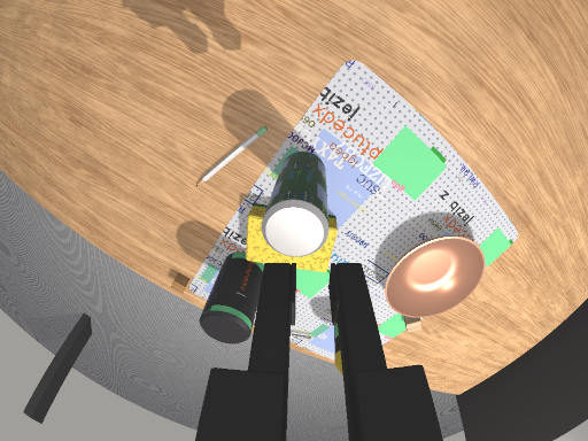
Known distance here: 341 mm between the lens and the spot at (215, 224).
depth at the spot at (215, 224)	341 mm
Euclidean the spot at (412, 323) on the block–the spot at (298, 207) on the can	319 mm
